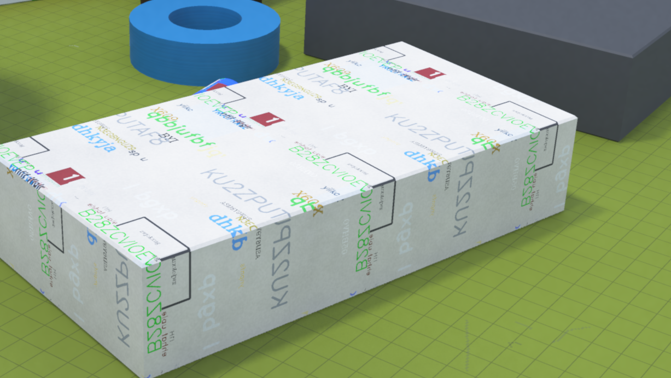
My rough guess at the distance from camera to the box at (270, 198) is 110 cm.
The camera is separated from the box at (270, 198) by 36.5 cm.
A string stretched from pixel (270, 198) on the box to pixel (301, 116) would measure 6 cm.
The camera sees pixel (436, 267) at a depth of 40.9 cm.
